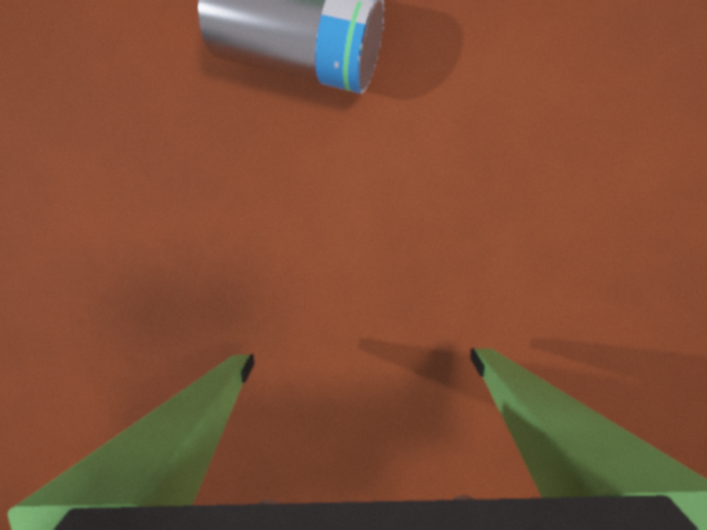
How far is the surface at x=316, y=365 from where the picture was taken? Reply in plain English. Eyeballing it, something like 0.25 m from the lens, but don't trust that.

Its depth is about 0.2 m.

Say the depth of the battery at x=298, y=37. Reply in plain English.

That's 0.145 m.

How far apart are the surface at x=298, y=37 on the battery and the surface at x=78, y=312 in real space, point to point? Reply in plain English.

It's about 0.179 m.

